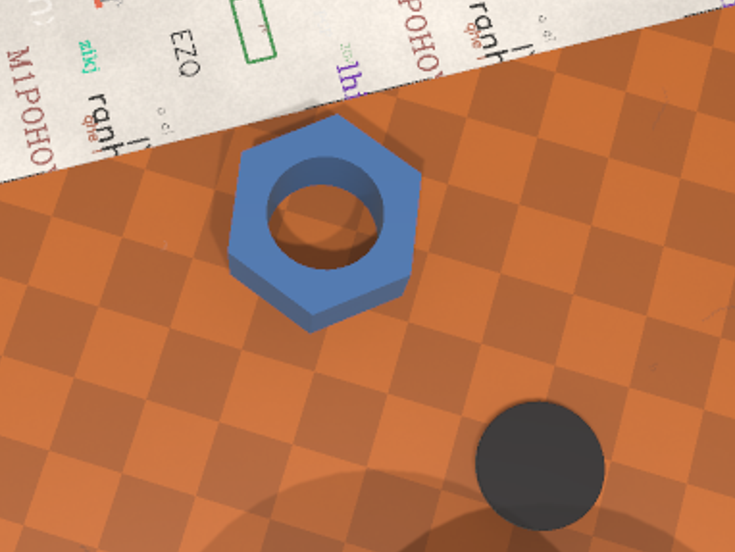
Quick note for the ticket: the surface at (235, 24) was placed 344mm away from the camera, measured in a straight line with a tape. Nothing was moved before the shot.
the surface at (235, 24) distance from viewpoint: 344mm
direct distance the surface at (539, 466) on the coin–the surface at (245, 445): 66mm
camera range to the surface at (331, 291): 309mm
